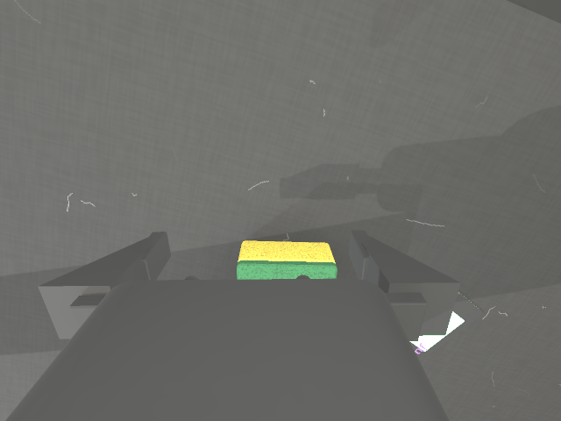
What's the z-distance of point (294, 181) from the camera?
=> About 7.9 in.
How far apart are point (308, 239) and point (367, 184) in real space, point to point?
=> About 2.3 in.
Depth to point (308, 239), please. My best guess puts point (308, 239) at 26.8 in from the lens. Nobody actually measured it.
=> About 8.6 in.
